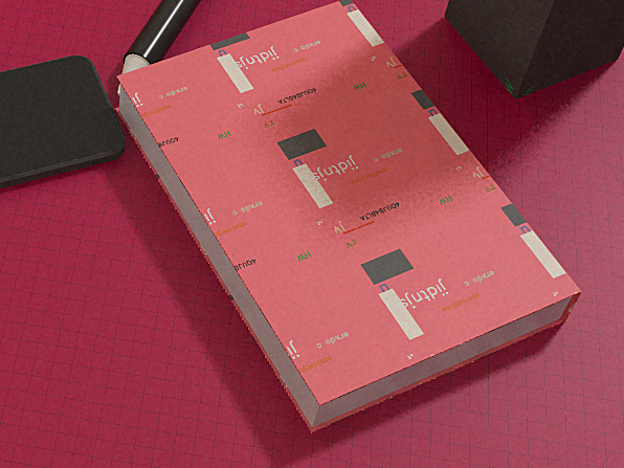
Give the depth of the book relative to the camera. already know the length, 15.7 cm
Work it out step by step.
True size: about 15.7 cm (as stated)
Endpoints: (246, 33), (451, 371)
Size in pixels = sqrt((451 - 246)^2 + (371 - 33)^2) = 395 px
Focal length: about 1380 px
Distance = focal length * true size / size in pixels = 1380 * 15.7 / 395 = 54.9 cm
